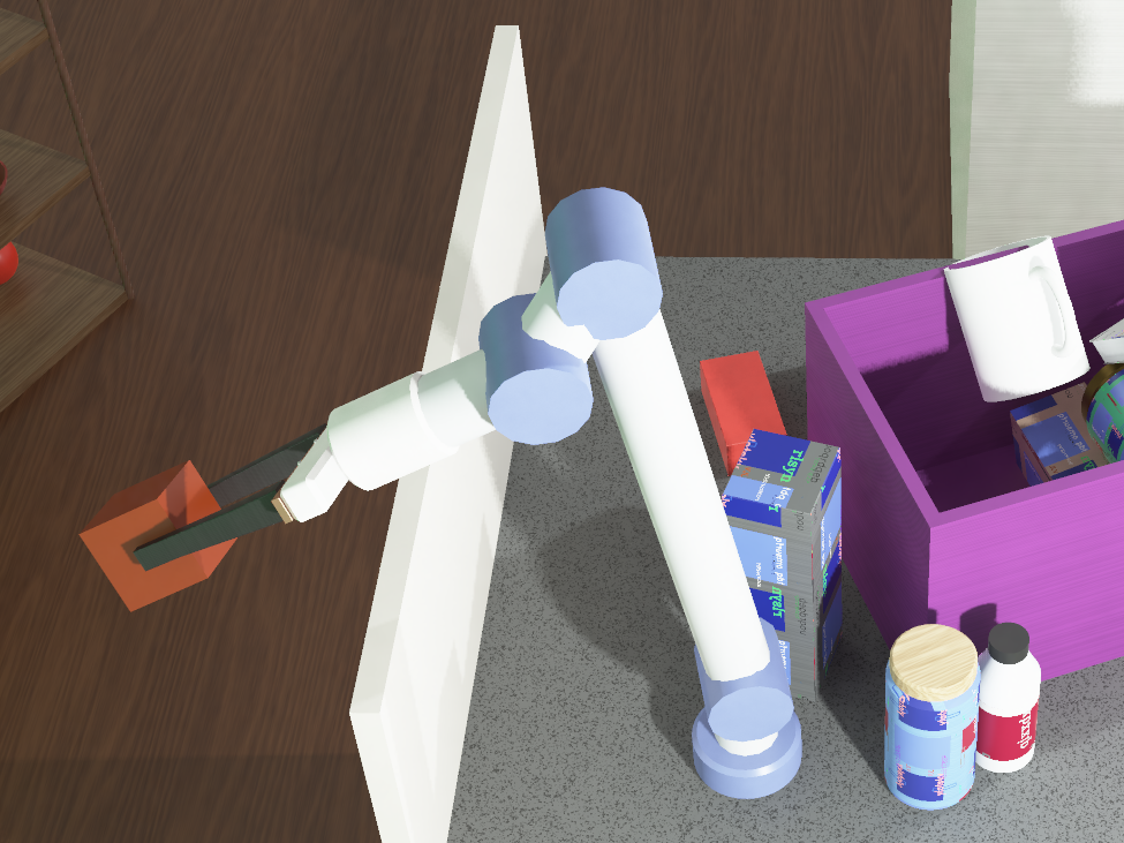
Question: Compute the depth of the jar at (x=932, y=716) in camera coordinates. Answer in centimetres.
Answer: approx. 167 centimeters

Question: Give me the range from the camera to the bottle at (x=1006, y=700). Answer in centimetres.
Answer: approx. 172 centimeters

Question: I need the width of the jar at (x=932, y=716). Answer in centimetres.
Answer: approx. 7 centimeters

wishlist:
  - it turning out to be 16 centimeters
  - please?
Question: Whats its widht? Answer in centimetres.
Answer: approx. 7 centimeters

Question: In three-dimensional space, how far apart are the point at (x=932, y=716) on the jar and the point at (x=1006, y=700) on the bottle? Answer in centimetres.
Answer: approx. 8 centimeters

